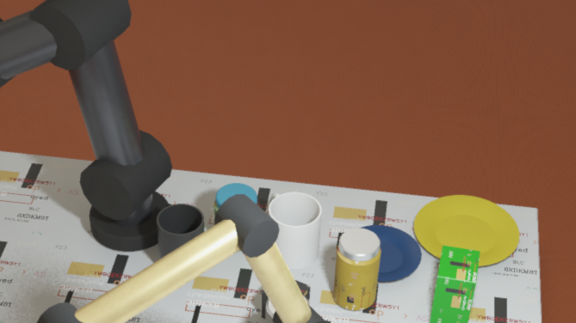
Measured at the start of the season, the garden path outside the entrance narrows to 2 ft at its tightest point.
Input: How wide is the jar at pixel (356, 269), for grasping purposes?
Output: ~0.2 ft
